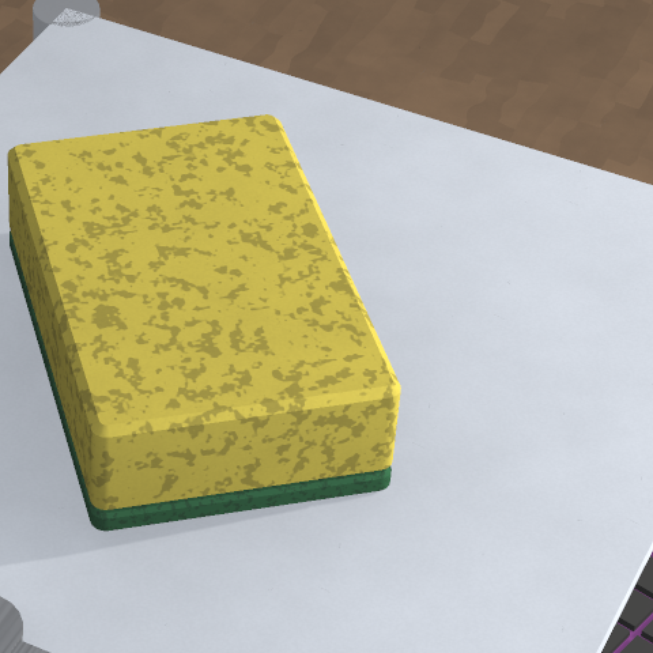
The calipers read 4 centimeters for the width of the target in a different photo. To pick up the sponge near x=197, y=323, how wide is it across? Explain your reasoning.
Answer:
Depth ~ 59.7 cm
Opposite edges: (39, 341), (358, 294)
Apparent size = sqrt((358 - 39)**2 + (341 - 294)**2) = 322 px
Focal length ~ 2440 px
Actual size = depth * apparent size / focal length = 59.7 * 322 / 2440 = 7.9 cm
